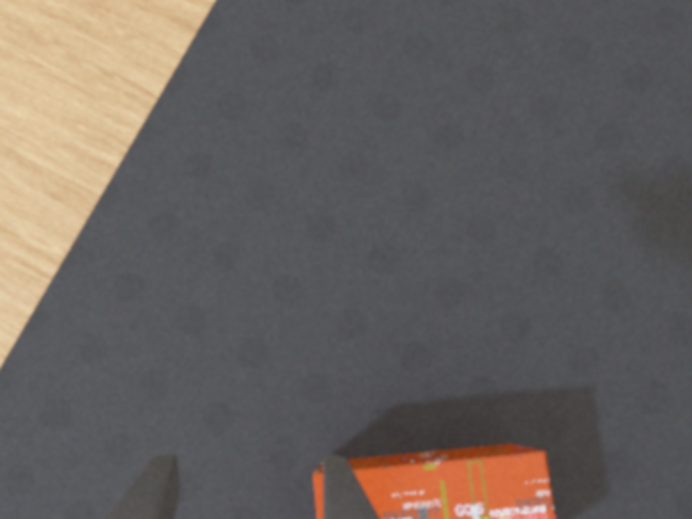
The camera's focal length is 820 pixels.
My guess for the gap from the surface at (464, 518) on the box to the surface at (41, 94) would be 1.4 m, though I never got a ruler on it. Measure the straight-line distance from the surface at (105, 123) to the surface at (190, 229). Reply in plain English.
The direct distance between the surface at (105, 123) and the surface at (190, 229) works out to 0.924 m.

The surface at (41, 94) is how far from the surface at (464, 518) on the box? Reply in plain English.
A straight line from the surface at (464, 518) on the box to the surface at (41, 94) would be 1.162 m long.

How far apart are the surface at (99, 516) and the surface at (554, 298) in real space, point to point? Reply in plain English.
Measured in 3D, the distance from the surface at (99, 516) to the surface at (554, 298) is 0.253 m.

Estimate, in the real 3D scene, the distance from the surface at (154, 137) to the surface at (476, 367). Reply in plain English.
From the surface at (154, 137) to the surface at (476, 367) it is 0.209 m.

